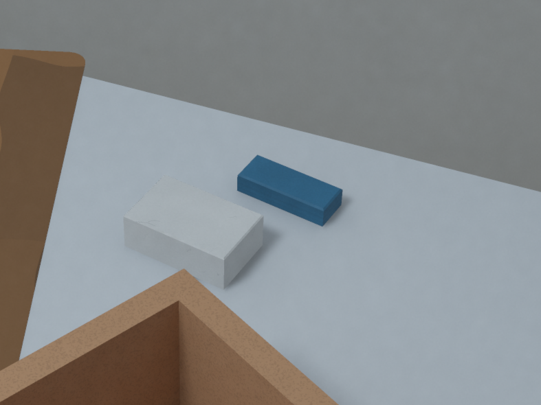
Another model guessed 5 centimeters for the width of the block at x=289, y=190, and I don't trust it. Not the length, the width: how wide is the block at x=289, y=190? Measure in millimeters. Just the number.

20

